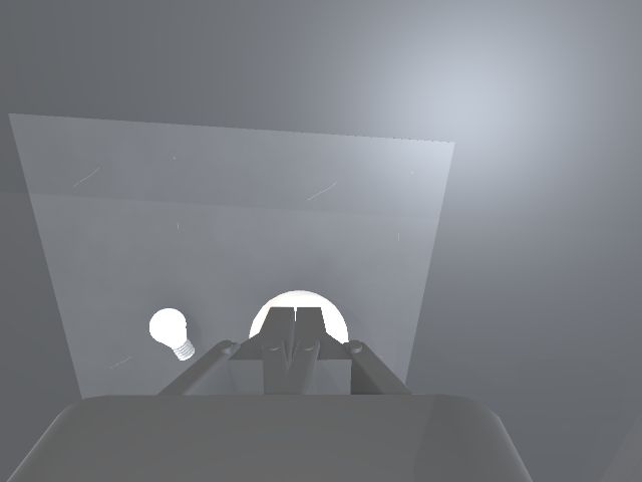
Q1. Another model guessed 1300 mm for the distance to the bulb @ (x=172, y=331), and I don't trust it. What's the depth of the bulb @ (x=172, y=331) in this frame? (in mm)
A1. 281

